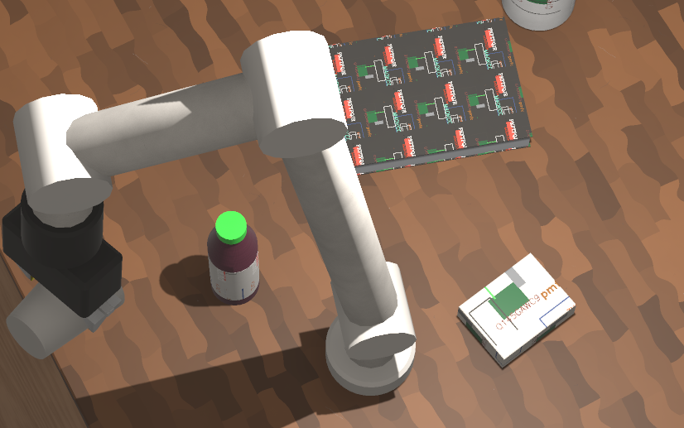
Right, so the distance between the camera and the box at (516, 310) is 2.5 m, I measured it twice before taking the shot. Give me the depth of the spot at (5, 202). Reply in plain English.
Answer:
2.57 m.
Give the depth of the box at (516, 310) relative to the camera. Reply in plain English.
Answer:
Depth: 2.5 m.
